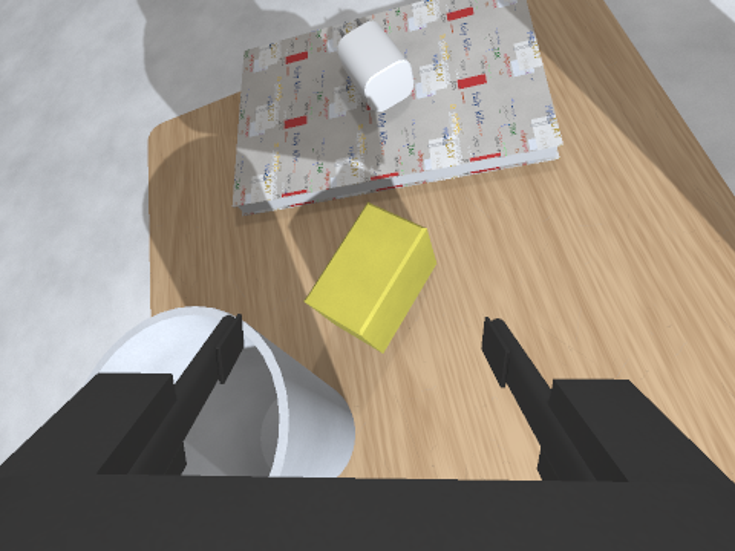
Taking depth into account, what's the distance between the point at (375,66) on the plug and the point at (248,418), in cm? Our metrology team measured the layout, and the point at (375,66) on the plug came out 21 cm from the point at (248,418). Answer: 21 cm
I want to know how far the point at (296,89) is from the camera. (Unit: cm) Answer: Roughly 30.5 cm
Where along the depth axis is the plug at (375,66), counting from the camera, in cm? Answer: Roughly 25.3 cm
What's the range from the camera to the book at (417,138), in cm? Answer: Roughly 26.5 cm
